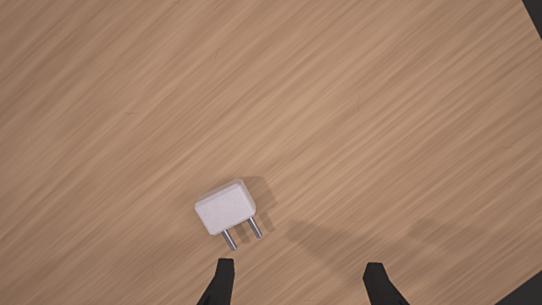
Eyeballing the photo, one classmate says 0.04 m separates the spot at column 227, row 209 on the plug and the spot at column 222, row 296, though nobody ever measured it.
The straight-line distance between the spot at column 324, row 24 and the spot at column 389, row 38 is 0.04 m.
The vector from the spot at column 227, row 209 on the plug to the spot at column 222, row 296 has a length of 0.05 m.
